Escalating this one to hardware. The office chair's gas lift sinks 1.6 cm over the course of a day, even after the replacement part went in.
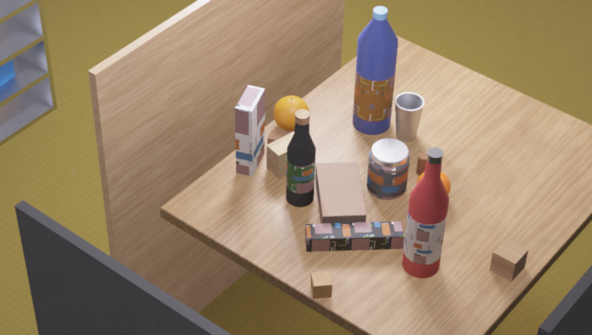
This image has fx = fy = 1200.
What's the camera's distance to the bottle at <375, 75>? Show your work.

Real size ≈ 8.4 cm
Endpoints: (356, 68), (394, 72)
Size in the image = √((394 - 356)² + (72 - 68)²) = 38 px
Distance from the camera = focal length · real size / size in the image = 1200 · 8.4 / 38 = 265.3 cm
